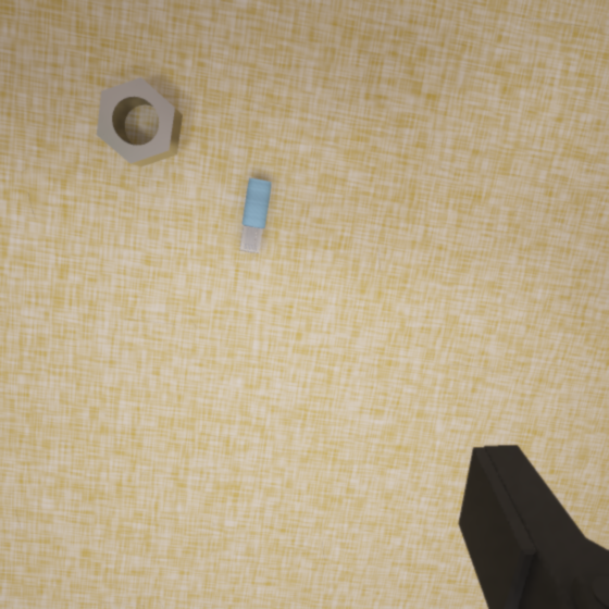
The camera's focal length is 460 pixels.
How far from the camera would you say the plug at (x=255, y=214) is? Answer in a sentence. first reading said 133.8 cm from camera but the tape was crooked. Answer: The camera is 26.5 cm from the plug at (x=255, y=214).
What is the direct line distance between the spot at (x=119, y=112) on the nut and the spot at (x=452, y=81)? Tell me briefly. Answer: About 19 cm, straight-line.
